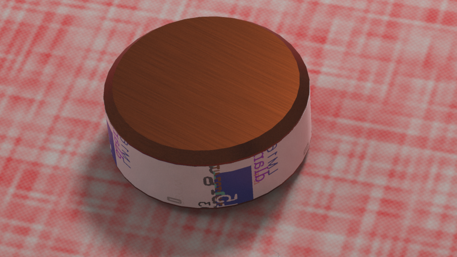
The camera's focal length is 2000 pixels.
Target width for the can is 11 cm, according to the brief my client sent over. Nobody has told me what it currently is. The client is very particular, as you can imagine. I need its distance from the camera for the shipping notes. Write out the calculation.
Physical size ≈ 8.3 cm
Opposite edges: (107, 127), (310, 98)
Size in pixels = √((310 - 107)² + (127 - 98)²) = 205 px
Depth = focal length · physical size / size in pixels = 2000 · 8.3 / 205 = 81.0 cm
